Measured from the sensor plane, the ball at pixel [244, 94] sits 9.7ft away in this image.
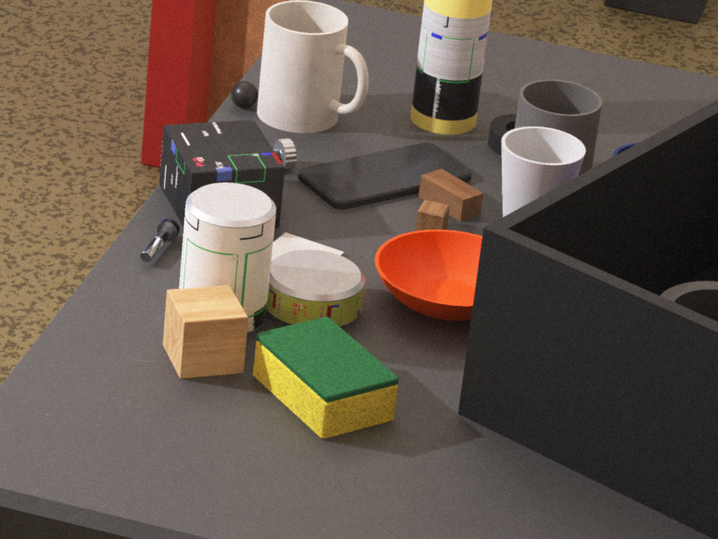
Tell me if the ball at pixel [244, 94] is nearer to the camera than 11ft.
Yep.
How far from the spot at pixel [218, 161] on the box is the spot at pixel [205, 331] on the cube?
1ft
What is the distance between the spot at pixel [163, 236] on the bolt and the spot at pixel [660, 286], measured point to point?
It comes to 1.6ft.
